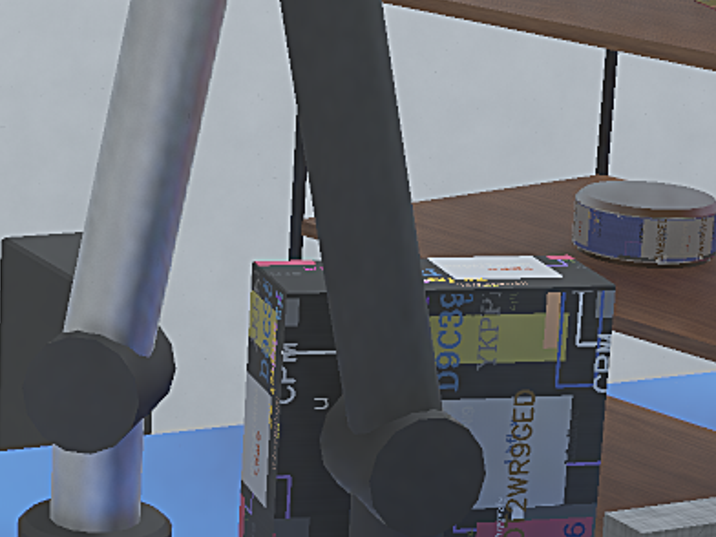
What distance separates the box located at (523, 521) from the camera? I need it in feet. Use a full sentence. The camera depth at the box located at (523, 521) is 4.2 ft.
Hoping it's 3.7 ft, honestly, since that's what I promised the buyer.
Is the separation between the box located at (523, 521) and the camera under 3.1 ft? no
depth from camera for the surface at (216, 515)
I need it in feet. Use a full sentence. In camera coordinates, the surface at (216, 515) has a depth of 5.1 ft.
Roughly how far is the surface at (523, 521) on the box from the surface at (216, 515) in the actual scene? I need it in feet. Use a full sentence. The 3D distance between the surface at (523, 521) on the box and the surface at (216, 515) comes to 1 ft.
